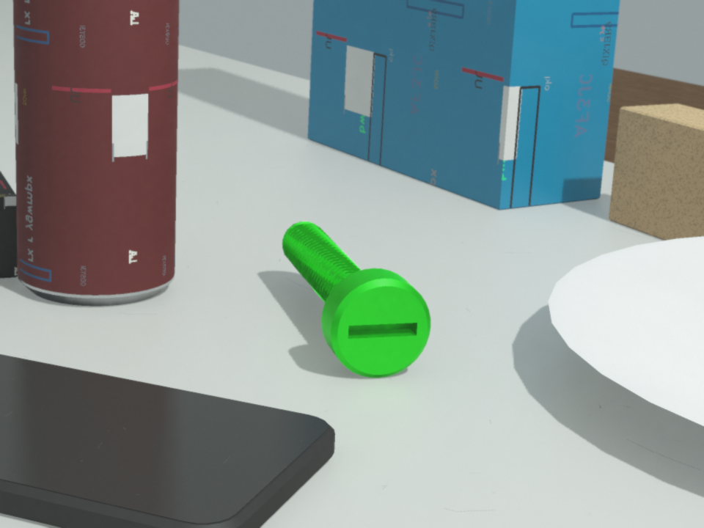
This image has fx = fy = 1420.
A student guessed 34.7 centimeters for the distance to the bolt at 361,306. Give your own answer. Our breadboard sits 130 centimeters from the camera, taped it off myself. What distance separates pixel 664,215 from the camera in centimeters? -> 58.5 cm
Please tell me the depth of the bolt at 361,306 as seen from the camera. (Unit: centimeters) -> 40.7 cm
